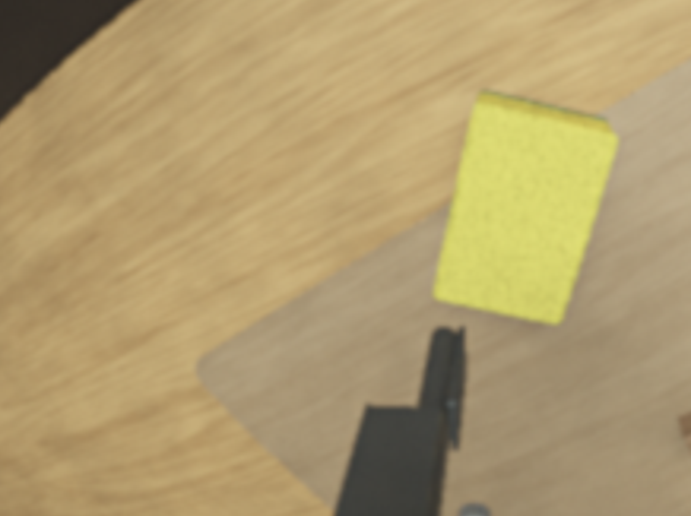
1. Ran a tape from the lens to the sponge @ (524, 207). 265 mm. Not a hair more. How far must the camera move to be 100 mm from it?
165 mm
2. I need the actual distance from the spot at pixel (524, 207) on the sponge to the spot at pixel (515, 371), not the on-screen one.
119 mm
